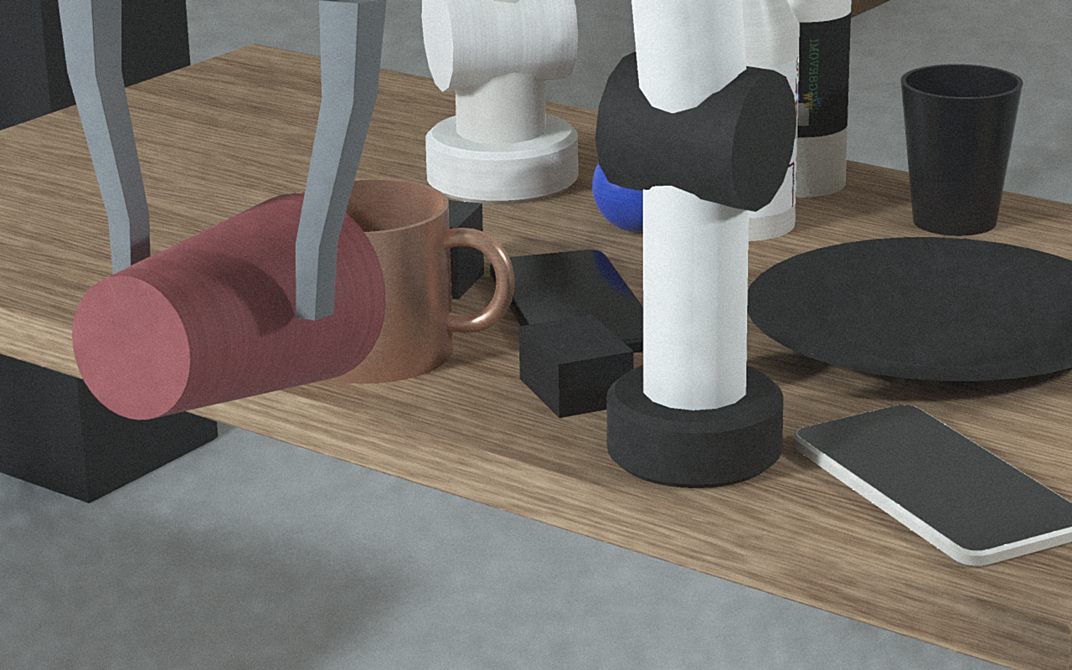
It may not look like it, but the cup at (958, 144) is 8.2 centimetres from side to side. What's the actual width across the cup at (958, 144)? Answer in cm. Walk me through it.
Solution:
Physical size ≈ 8.2 cm, as given
So the width is 8.2 cm.
